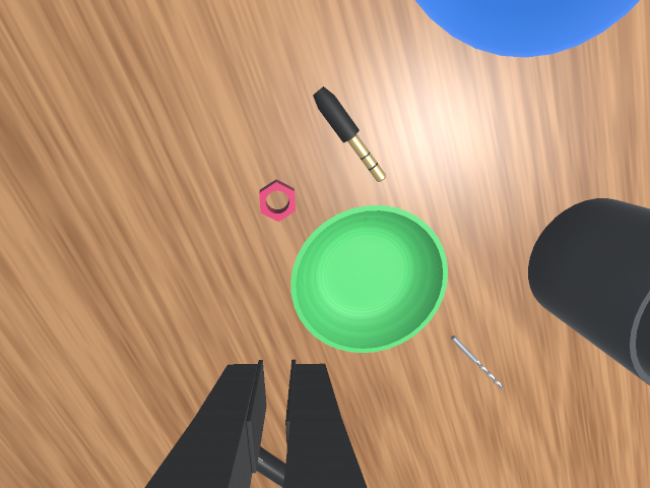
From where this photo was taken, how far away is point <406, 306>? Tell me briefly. Close to 25.5 cm.
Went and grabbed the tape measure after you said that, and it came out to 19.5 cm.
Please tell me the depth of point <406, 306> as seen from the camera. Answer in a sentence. The camera is 19.5 cm from point <406, 306>.
